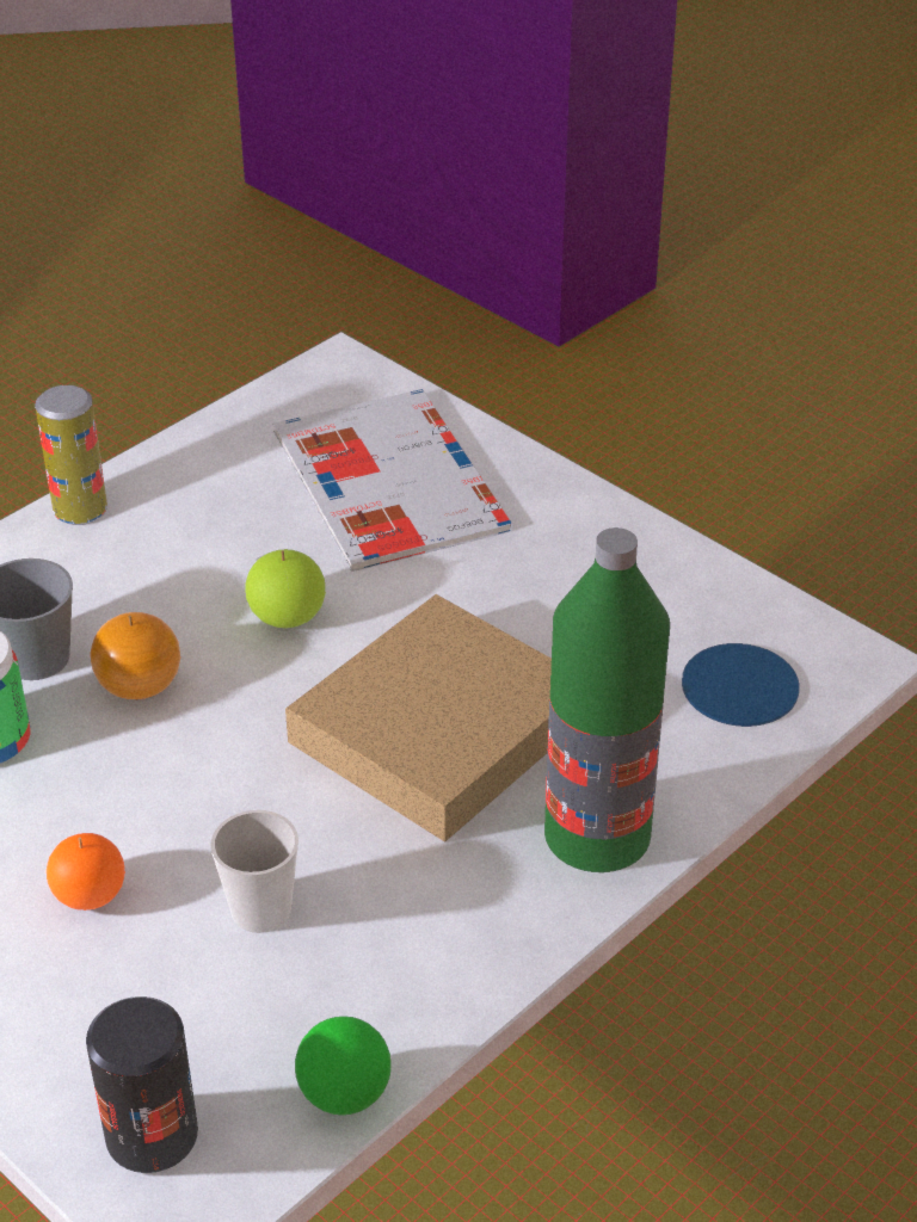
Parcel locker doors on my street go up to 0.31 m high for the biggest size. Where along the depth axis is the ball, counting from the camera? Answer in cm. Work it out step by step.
True size: about 6.7 cm
Edges: (308, 1099), (377, 1031)
Size in the image = sqrt((377 - 308)^2 + (1099 - 1031)^2) = 97 px
Focal length: about 2040 px
Distance = focal length * true size / size in the image = 2040 * 6.7 / 97 = 140.9 cm
